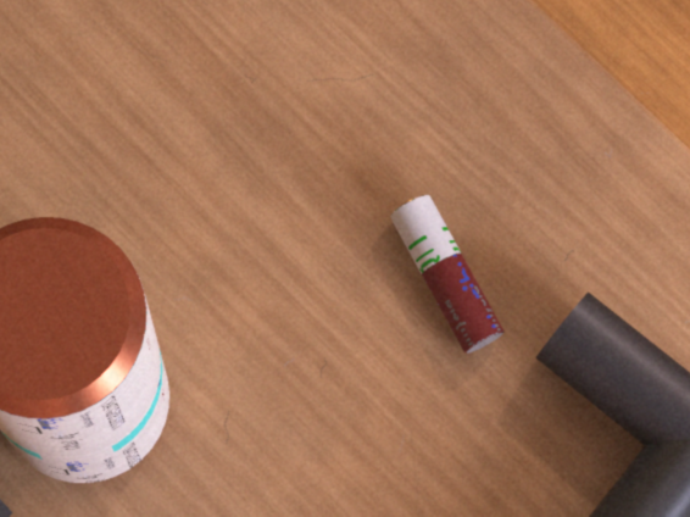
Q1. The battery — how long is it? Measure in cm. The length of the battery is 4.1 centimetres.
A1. 4.1 cm

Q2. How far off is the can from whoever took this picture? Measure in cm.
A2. 45.7 cm

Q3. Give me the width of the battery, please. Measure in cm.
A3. 1.1 cm

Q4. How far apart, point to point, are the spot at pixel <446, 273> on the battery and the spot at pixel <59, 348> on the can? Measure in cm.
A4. 13.5 cm

